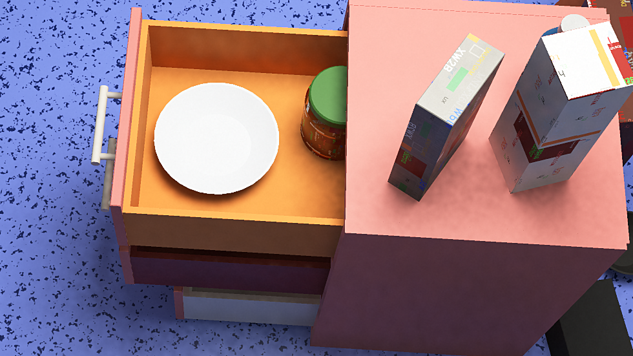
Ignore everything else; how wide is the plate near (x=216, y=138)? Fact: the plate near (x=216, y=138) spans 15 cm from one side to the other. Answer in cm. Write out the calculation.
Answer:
Actual size ~ 15.0 cm (as stated)
No estimate is needed, so the answer is 15.0 cm.
